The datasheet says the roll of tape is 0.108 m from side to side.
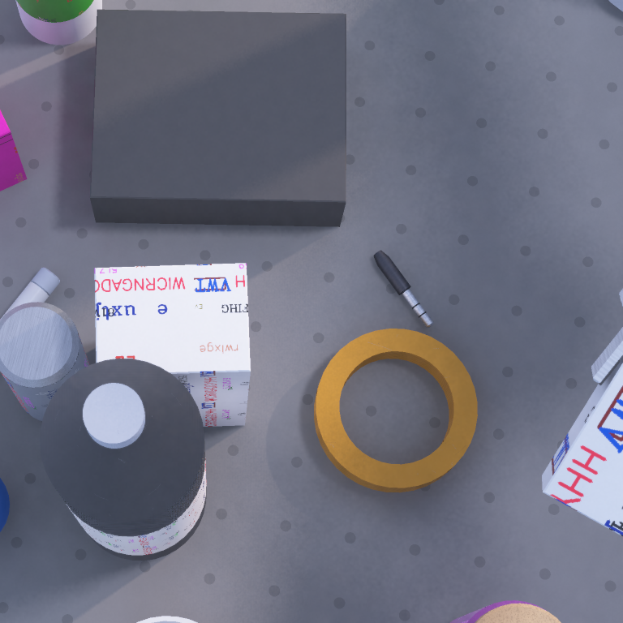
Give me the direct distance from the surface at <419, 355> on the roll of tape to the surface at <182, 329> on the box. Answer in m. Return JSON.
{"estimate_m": 0.224}
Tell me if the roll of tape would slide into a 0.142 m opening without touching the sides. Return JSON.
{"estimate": true}
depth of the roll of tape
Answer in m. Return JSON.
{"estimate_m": 1.118}
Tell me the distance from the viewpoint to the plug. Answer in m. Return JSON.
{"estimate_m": 1.144}
